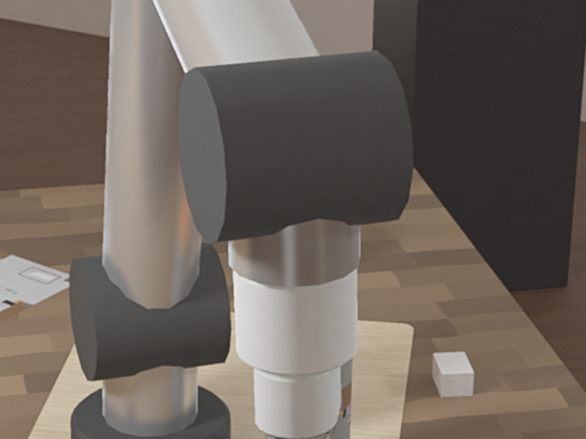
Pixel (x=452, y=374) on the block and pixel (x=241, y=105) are 26 in apart.
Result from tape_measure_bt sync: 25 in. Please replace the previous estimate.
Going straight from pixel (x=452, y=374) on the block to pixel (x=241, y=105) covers 25 in.
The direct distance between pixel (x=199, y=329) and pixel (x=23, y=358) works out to 11 in.
